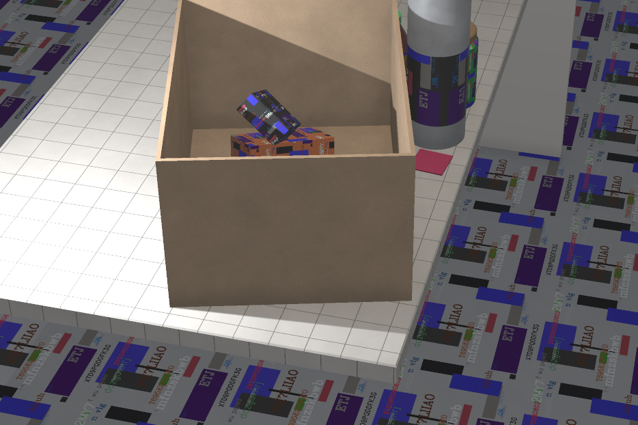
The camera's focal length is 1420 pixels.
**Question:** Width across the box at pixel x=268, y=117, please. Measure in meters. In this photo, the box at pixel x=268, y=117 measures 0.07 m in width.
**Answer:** 0.07 m.

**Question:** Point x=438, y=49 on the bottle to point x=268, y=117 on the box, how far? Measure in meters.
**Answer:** 0.28 m.

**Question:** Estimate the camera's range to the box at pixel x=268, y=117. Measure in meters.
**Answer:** 1.77 m.

